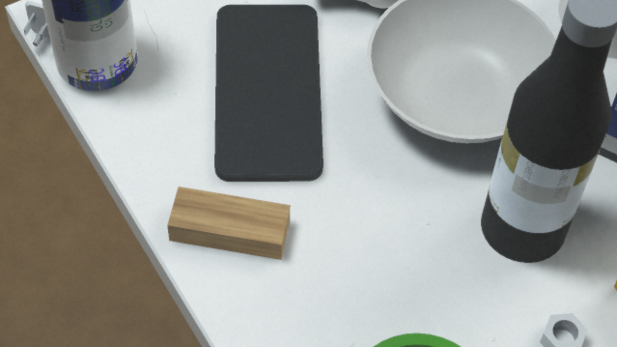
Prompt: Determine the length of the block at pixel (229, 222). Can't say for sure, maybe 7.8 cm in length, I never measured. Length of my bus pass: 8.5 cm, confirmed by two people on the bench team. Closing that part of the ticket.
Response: 8 cm

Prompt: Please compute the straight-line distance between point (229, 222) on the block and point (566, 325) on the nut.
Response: 23.4 cm

